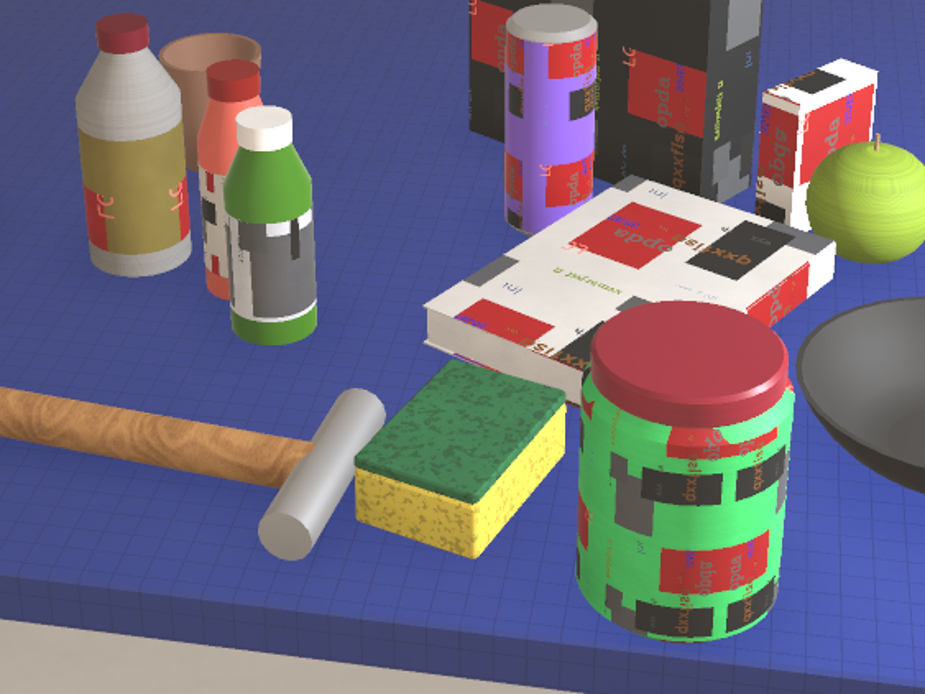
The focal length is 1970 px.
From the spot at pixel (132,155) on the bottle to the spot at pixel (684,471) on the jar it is 43 centimeters.
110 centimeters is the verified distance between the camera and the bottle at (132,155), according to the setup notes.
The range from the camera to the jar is 78.6 centimeters.
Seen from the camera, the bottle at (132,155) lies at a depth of 110 centimeters.
